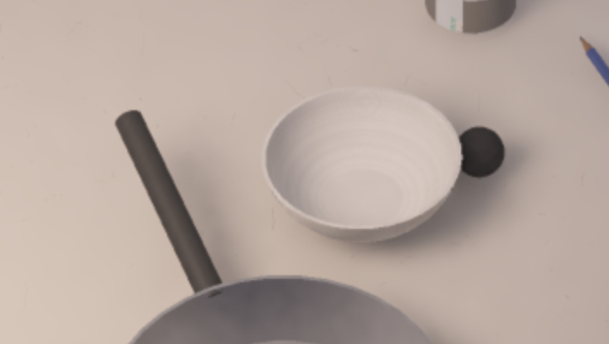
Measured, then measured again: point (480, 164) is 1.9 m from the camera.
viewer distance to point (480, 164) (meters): 1.9
